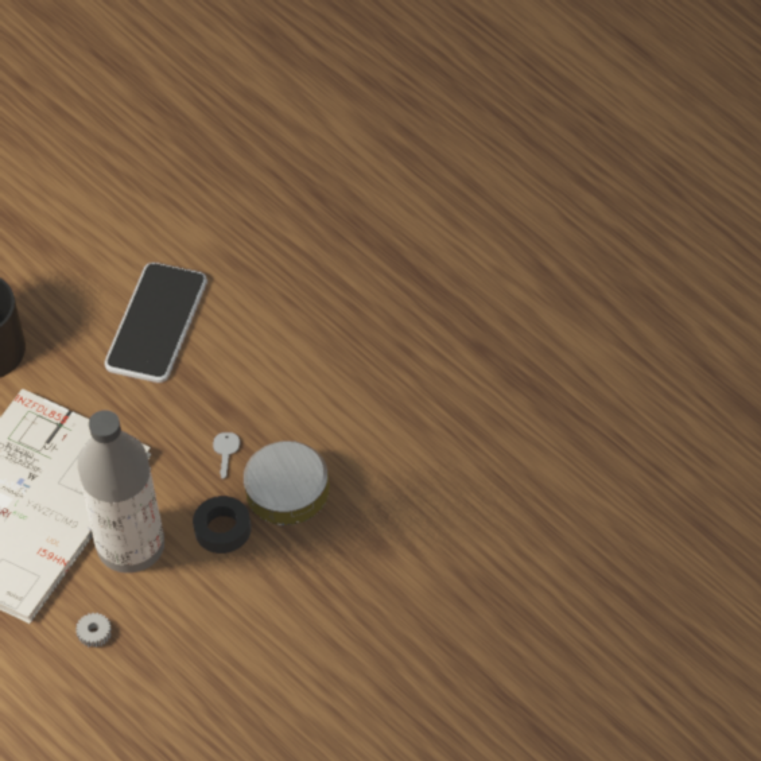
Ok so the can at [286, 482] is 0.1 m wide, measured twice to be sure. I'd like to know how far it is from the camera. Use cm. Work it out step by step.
Actual size = 10.0 cm (as stated)
Edges: (244, 482), (327, 482)
Size in pixels = 327 - 244 = 83 px
Focal length ~ 3740 px
Depth = focal length * actual size / size in pixels = 3740 * 10.0 / 83 = 450.6 cm
